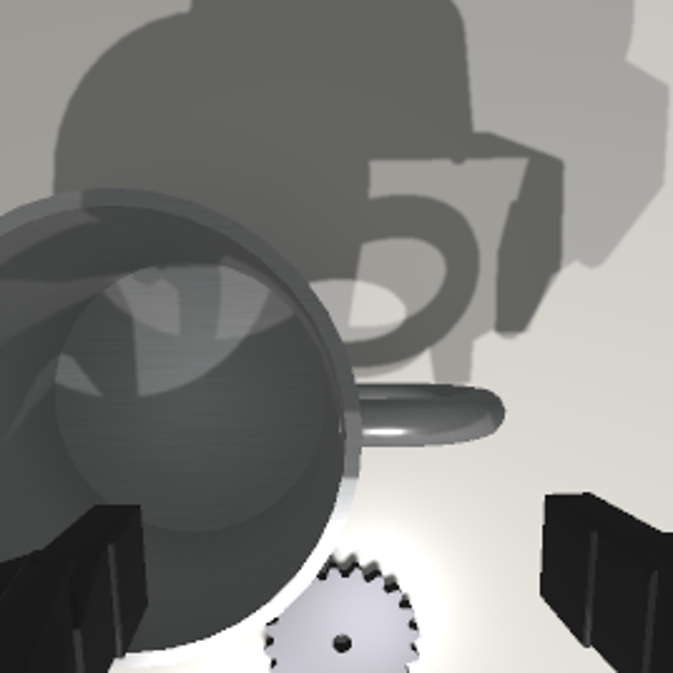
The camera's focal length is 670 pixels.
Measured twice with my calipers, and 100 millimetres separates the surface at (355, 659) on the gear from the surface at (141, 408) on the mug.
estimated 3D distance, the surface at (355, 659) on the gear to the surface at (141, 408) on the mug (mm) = 100
